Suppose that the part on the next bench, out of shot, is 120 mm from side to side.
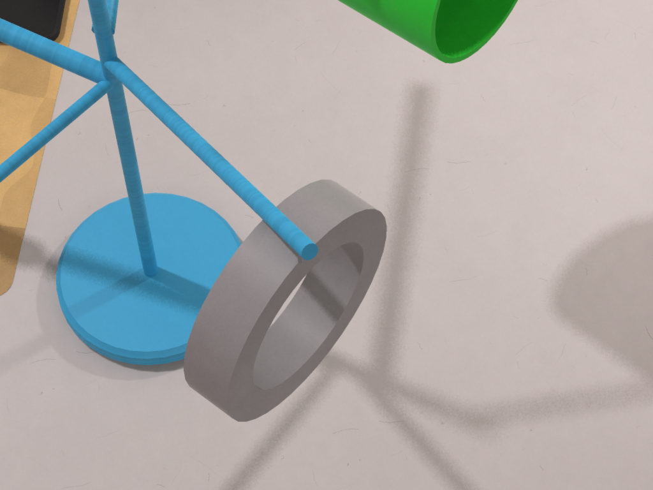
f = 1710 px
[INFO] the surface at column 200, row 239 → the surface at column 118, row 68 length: 218 mm
